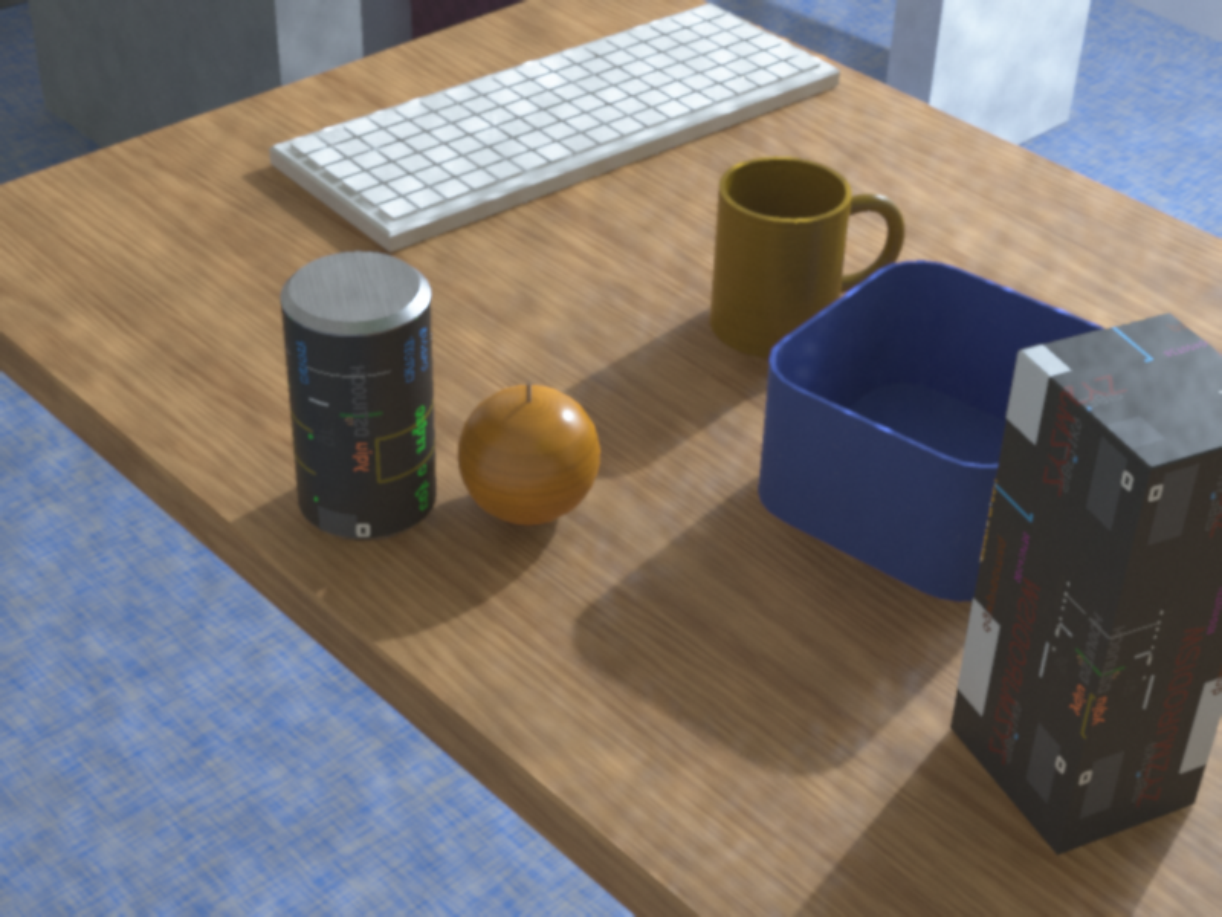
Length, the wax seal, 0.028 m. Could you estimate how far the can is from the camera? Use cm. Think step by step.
Physical size: about 13.3 cm
Edges: (354, 252), (363, 539)
Apparent size = sqrt((363 - 354)^2 + (539 - 252)^2) = 287 px
Focal length: about 1970 px
Depth = focal length * physical size / apparent size = 1970 * 13.3 / 287 = 91.3 cm
